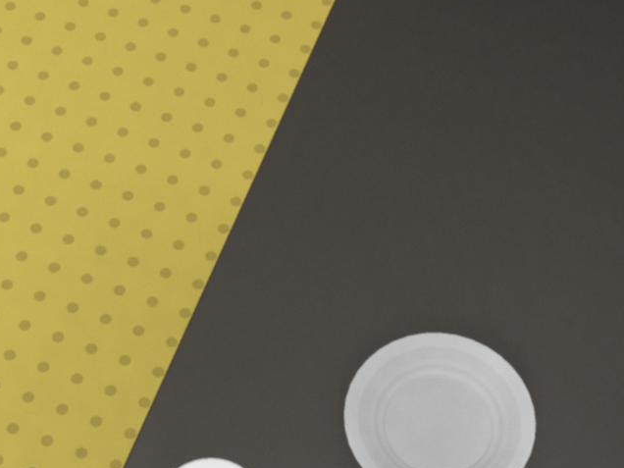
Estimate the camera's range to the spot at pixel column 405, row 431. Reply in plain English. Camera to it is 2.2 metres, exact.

That's given as 2.2 metres.

